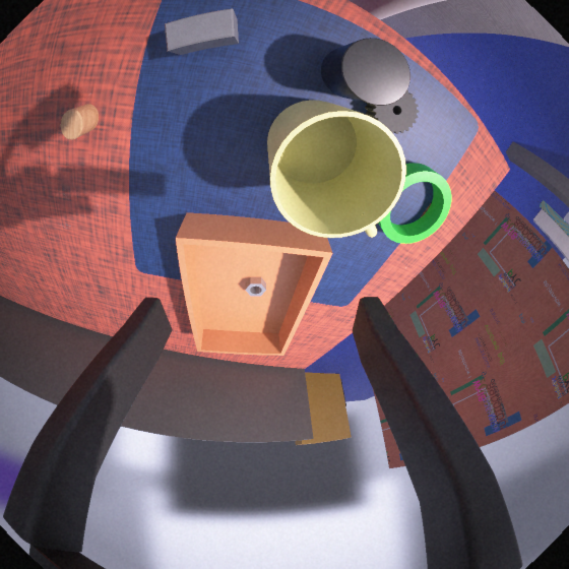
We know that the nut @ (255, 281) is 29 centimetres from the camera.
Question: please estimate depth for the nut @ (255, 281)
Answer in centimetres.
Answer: The camera is 29 centimetres from the nut @ (255, 281).

